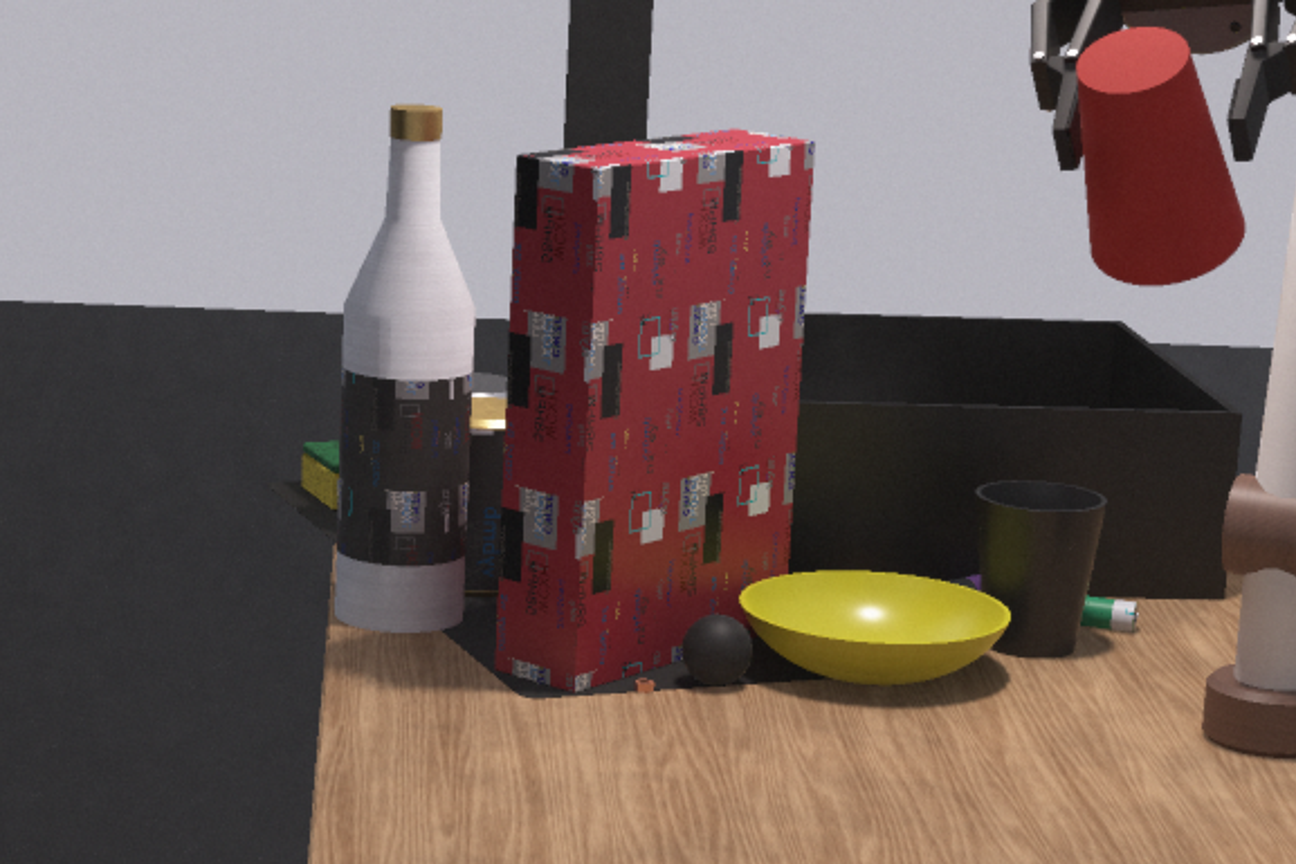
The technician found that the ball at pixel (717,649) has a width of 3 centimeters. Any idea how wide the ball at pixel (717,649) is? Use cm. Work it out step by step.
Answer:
Real size = 3.0 cm (given)
So the width is 3.0 cm.
